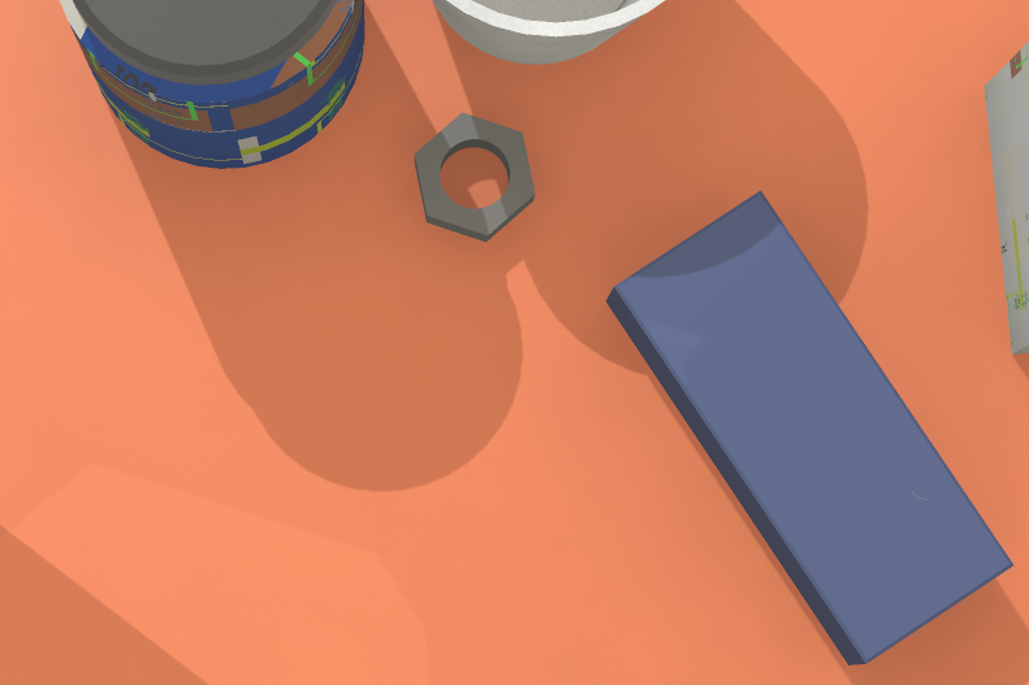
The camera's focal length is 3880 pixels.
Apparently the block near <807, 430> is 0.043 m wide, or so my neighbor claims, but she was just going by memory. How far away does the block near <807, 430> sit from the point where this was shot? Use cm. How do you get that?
True size ≈ 4.3 cm
Opposite edges: (727, 483), (886, 377)
Apparent size = √((886 - 727)² + (483 - 377)²) = 191 px
Distance from the camera = focal length × true size / apparent size = 3880 × 4.3 / 191 = 87.4 cm
